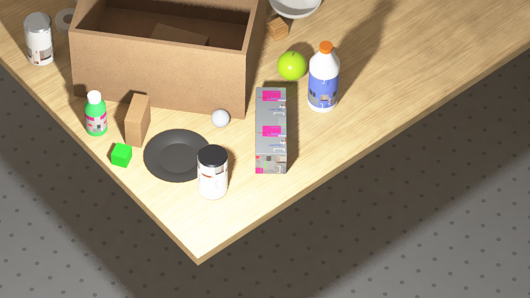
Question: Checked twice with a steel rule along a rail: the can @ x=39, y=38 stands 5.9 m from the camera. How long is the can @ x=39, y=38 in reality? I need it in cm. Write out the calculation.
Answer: Distance from the camera ≈ 590.0 cm (your figure)
Edges: (36, 12), (42, 65)
Size in the image = √((42 − 36)² + (65 − 12)²) = 53 px
Focal length ≈ 1840 px
Physical size = distance from the camera × size in the image ÷ focal length = 590.0 × 53 ÷ 1840 = 17.0 cm
